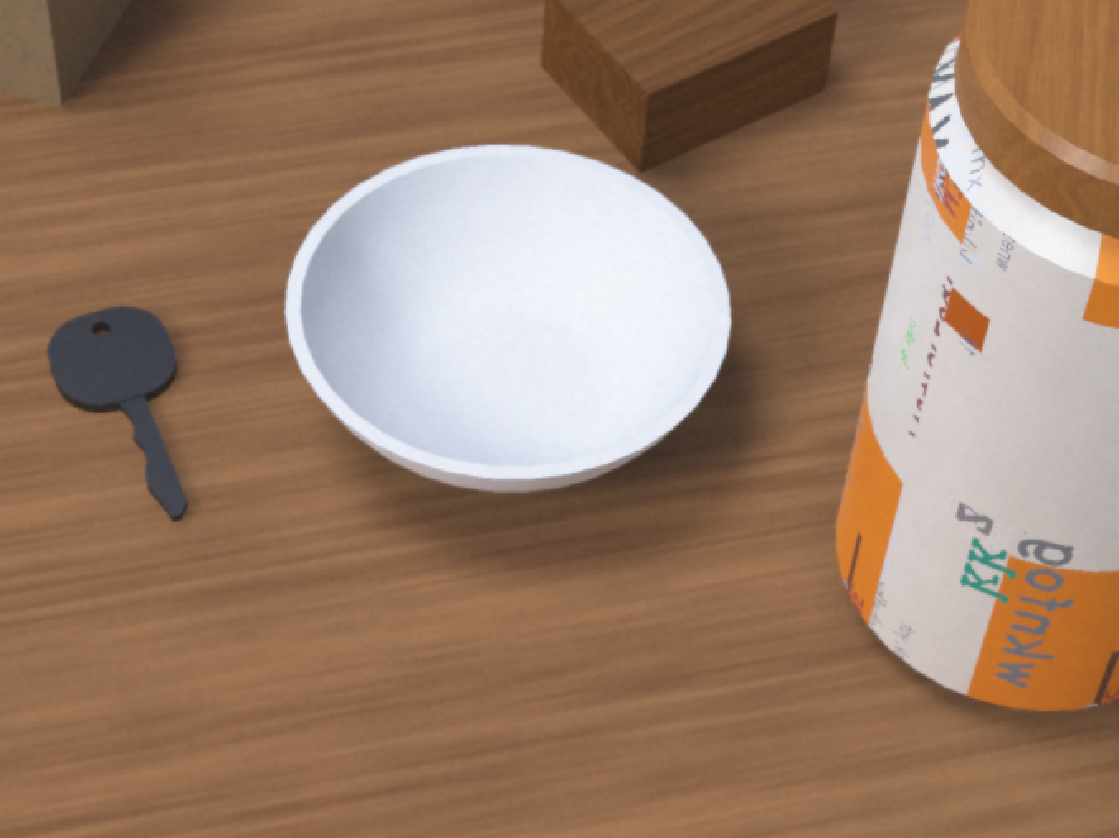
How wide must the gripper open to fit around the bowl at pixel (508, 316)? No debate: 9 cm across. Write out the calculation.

True size = 9.0 cm (from the question)
There's nothing to calculate: the width is 9.0 cm.
